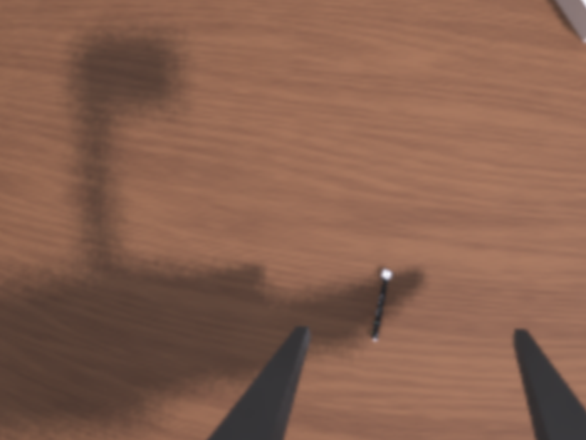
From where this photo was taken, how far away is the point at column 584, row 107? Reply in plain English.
The z-distance from the camera to the point at column 584, row 107 is 187mm.
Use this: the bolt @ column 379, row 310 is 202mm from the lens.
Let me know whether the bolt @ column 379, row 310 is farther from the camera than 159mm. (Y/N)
Y.
